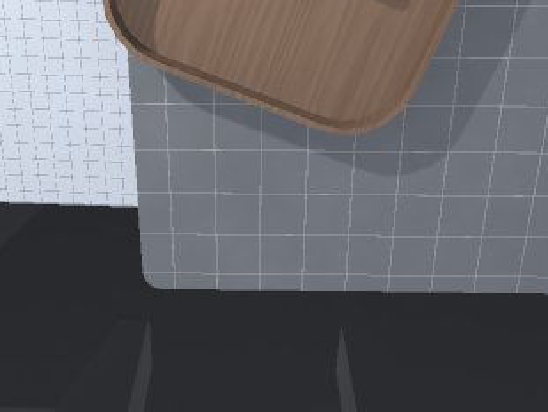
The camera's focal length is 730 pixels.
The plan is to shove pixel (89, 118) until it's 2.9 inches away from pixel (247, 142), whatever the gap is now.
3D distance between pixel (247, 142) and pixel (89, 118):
3.7 inches
